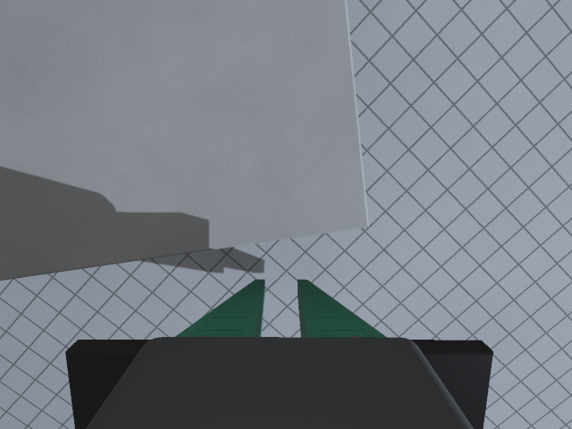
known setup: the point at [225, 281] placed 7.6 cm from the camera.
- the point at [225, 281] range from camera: 7.6 cm.
